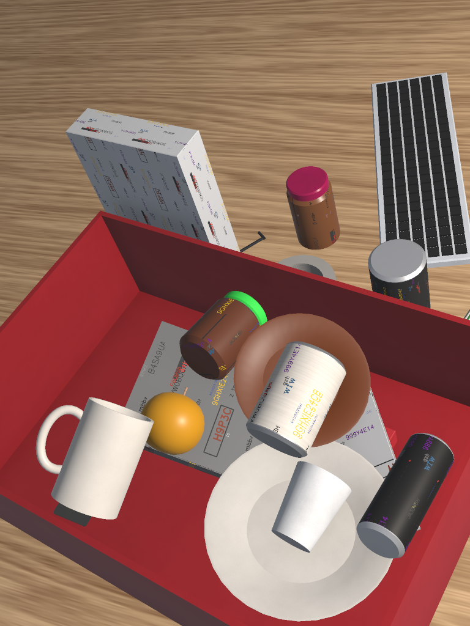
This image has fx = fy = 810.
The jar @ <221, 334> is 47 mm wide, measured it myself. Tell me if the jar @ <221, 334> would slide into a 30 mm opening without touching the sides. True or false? False.
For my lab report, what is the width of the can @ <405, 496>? About 39 mm.
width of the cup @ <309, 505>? About 42 mm.
